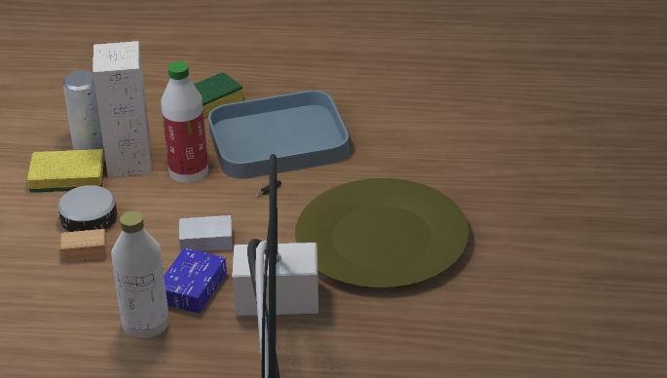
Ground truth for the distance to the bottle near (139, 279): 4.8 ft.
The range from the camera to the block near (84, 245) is 5.2 ft.
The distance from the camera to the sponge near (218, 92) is 5.9 ft.
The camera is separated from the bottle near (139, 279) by 4.8 ft.
